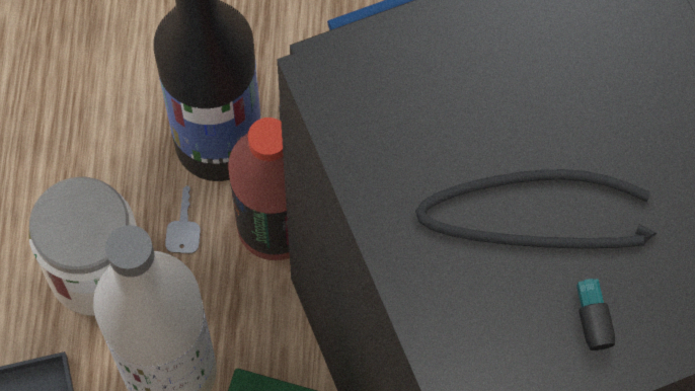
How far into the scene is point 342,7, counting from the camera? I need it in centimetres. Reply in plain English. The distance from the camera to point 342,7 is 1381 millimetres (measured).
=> The camera sees point 342,7 at a depth of 138.1 centimetres.
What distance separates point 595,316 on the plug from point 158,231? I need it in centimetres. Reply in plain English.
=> The segment joining point 595,316 on the plug and point 158,231 has a length of 52.9 centimetres.
